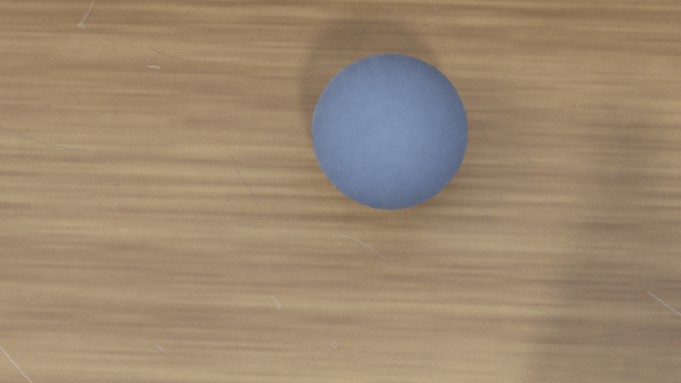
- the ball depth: 0.6 m
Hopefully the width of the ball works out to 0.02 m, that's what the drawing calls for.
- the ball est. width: 0.07 m
